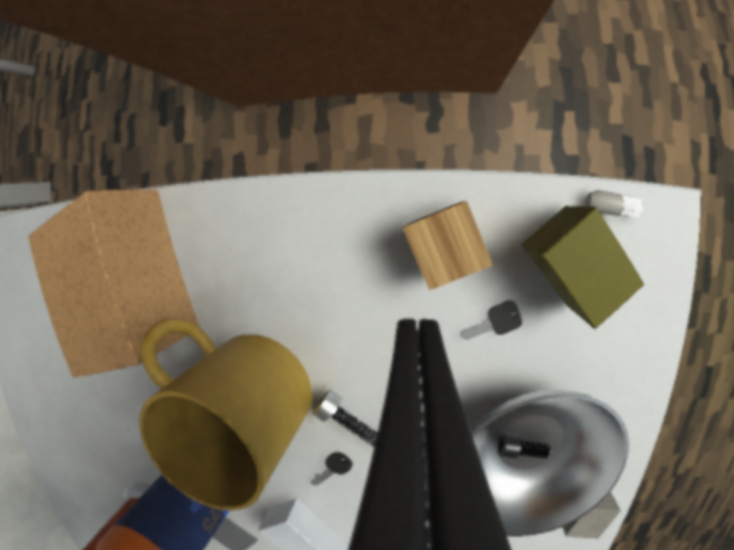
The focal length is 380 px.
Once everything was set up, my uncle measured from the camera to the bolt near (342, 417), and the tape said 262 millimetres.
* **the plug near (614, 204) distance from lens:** 204 millimetres
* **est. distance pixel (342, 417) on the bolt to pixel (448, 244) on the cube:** 148 millimetres
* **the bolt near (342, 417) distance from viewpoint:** 262 millimetres
